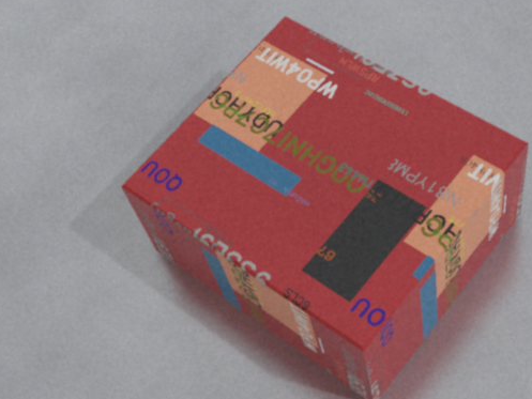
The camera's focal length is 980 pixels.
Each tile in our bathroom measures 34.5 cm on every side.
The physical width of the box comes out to 8.7 cm.
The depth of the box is 24.8 cm.
